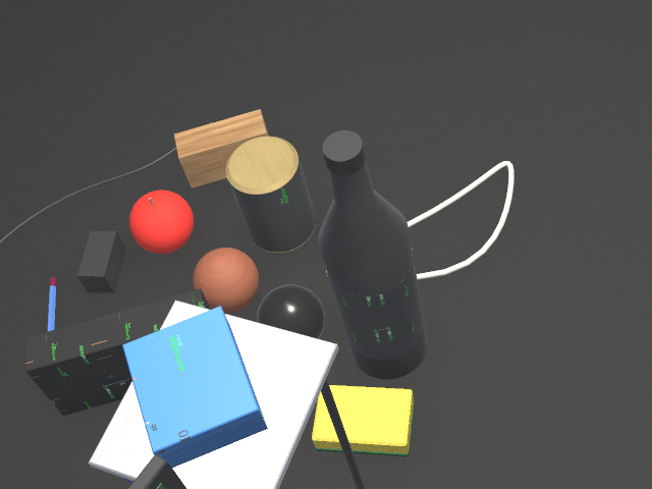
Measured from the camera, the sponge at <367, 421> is 0.94 metres away.
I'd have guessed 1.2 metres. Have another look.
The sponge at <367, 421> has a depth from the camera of 0.94 metres.
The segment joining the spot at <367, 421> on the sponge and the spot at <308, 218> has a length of 0.24 metres.
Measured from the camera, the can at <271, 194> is 1.01 metres away.
